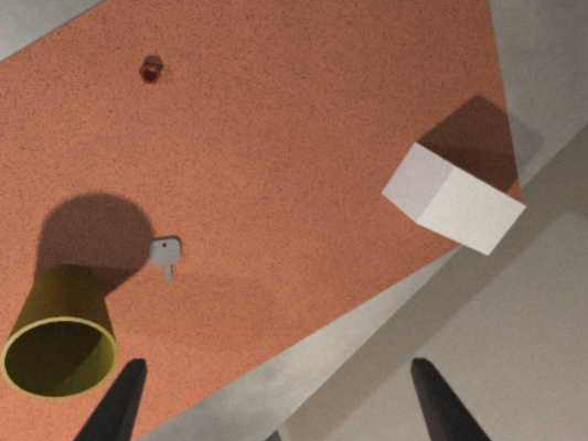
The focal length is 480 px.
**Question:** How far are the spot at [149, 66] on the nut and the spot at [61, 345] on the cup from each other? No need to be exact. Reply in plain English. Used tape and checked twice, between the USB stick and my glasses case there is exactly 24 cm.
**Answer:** About 23 cm.

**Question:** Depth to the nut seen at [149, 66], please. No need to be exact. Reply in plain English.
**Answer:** Its depth is about 33 cm.

